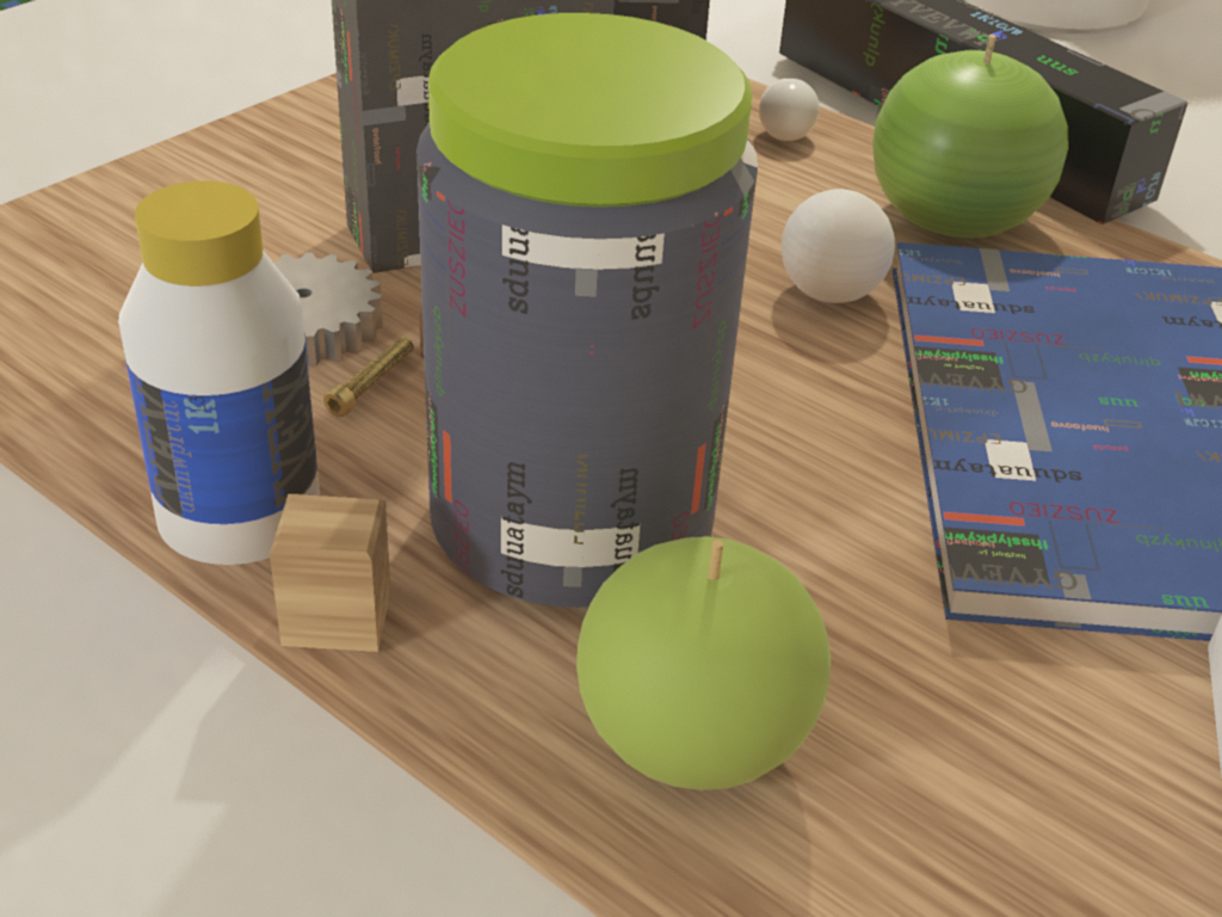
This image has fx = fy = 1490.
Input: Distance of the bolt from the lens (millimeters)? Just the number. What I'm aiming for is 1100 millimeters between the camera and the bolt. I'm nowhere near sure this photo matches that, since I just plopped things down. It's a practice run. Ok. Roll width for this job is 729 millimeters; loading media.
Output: 476
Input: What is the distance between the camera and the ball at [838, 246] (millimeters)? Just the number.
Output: 509
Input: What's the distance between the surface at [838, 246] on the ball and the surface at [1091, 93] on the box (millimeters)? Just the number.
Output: 149
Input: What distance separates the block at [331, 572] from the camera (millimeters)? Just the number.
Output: 373
